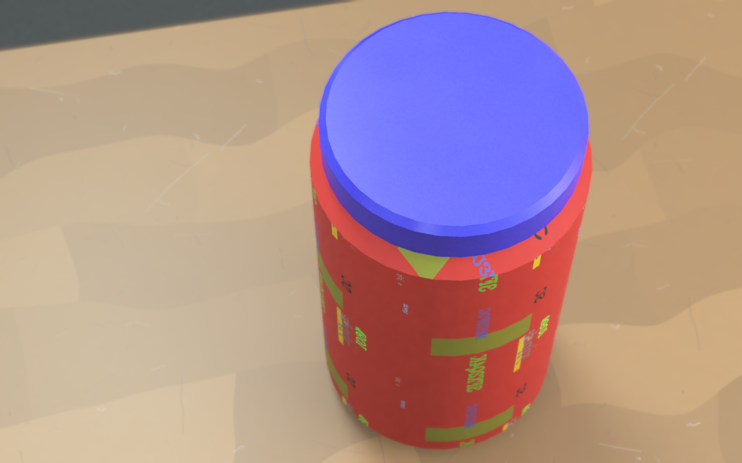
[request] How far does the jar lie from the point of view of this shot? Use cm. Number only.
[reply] 37.5
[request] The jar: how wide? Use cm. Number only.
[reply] 7.6
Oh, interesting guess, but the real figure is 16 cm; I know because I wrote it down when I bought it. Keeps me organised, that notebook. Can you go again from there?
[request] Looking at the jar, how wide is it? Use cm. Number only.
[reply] 16
